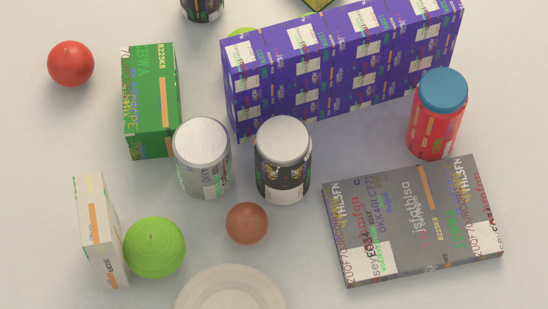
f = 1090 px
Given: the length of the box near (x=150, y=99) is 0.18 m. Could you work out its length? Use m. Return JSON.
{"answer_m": 0.18}
